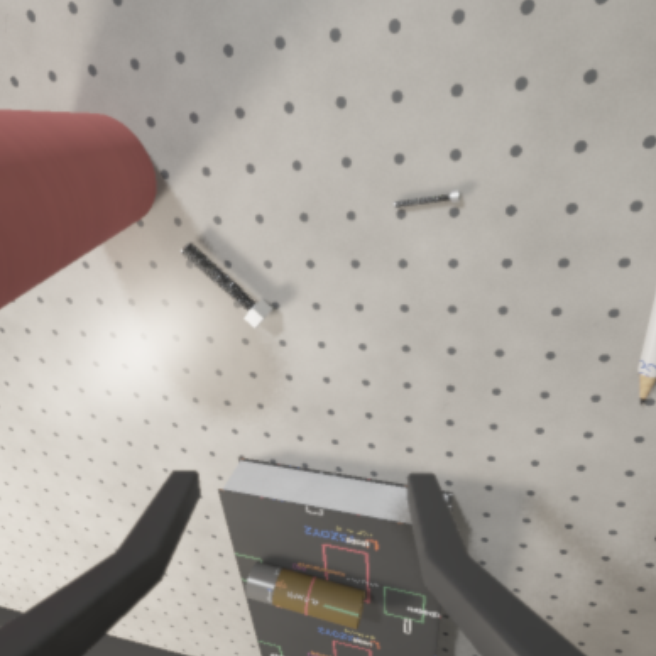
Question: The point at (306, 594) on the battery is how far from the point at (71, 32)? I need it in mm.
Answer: Approx. 298 mm.

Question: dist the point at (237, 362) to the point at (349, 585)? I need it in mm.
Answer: Approx. 154 mm.

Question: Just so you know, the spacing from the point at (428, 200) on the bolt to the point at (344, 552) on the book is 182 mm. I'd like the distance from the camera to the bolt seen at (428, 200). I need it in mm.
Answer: Approx. 168 mm.

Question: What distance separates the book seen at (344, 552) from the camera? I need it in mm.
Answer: Approx. 241 mm.

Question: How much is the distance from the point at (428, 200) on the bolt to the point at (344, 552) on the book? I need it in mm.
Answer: 182 mm.

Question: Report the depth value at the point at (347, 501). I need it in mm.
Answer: Approx. 235 mm.

